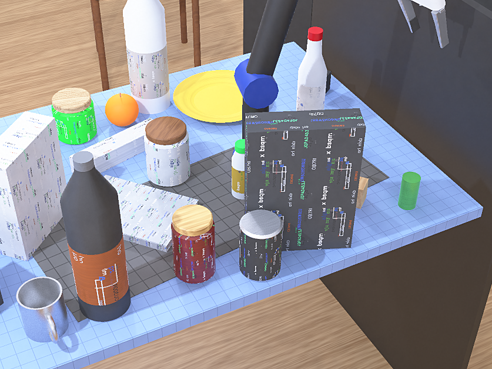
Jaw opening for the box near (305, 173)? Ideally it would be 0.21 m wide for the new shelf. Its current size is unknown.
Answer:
0.2 m.
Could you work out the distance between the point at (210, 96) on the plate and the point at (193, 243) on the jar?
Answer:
0.61 m.
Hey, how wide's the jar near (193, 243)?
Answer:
0.07 m.
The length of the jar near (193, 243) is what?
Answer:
0.14 m.
